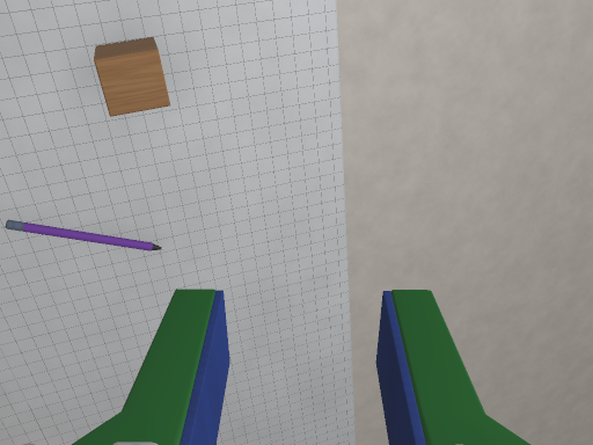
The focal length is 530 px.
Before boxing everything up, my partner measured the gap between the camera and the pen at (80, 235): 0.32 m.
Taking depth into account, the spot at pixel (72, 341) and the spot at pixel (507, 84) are 0.87 m apart.
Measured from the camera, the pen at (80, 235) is 0.32 m away.
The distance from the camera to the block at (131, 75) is 0.26 m.
